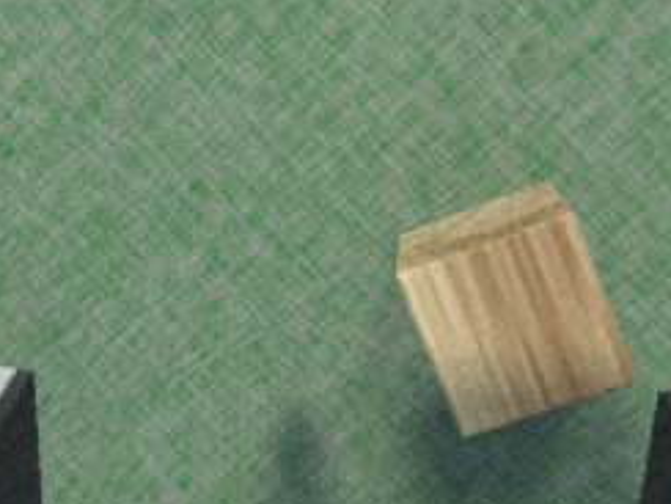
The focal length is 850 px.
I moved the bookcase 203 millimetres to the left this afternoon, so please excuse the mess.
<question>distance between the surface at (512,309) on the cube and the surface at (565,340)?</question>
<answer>15 millimetres</answer>
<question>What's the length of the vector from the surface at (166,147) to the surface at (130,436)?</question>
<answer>95 millimetres</answer>
